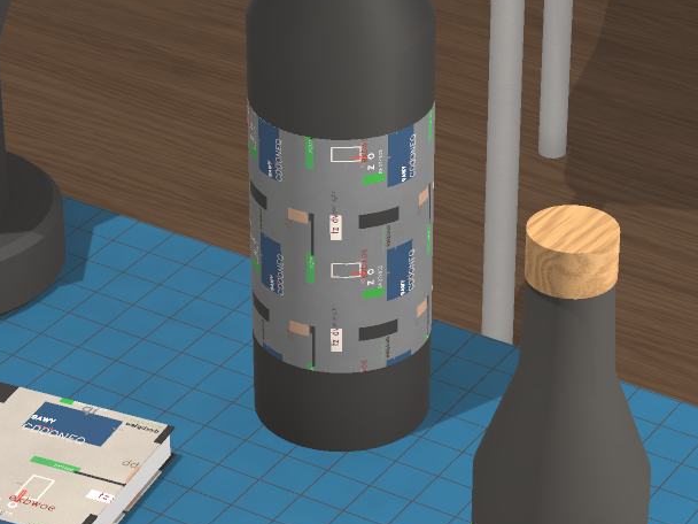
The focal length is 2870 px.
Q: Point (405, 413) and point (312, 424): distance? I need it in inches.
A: 1.6in
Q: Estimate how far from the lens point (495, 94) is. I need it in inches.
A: 95.2in
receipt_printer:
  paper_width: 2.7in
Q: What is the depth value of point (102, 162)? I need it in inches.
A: 112.8in
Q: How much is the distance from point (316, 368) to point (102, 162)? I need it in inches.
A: 66.9in
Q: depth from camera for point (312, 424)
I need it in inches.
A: 47.4in
